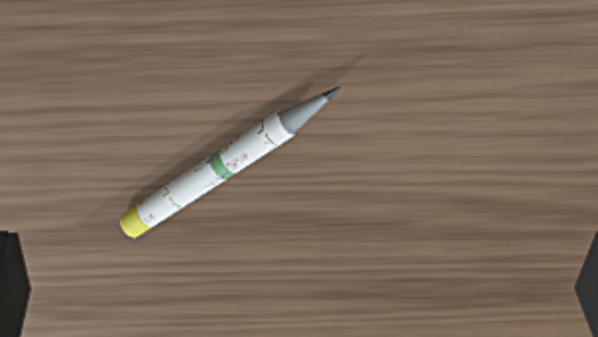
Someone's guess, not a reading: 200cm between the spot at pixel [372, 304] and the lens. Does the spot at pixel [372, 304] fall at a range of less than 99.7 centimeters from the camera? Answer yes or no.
Yes
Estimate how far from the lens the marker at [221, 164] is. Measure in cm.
33.6 centimeters
